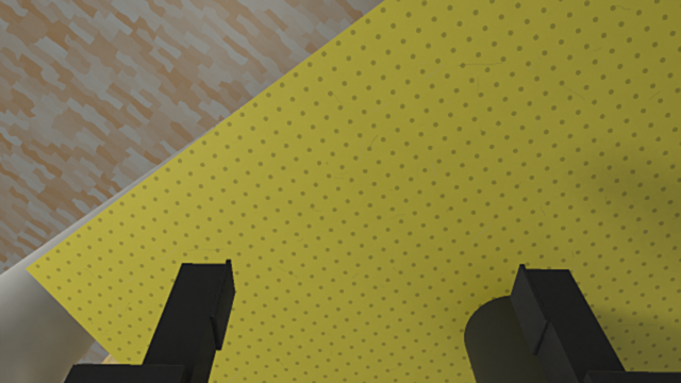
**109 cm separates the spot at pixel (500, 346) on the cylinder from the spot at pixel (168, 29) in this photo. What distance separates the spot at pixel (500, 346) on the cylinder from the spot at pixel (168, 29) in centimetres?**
109 centimeters

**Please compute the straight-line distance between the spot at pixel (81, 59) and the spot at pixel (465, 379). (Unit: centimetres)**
approx. 117.3 centimeters

